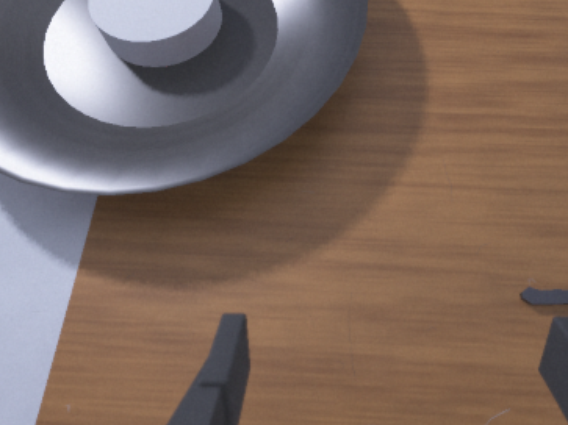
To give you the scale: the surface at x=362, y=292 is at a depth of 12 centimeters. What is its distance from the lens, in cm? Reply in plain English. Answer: It's 12 centimeters away.
